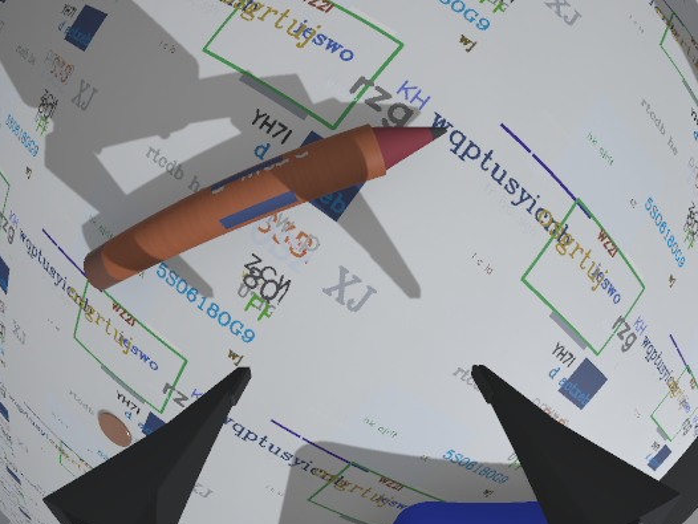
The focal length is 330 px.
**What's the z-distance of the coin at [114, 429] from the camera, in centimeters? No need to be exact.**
Approx. 14 cm

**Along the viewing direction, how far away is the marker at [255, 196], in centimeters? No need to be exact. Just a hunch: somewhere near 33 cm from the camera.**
Approx. 10 cm

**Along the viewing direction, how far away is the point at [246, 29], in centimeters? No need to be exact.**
Approx. 10 cm

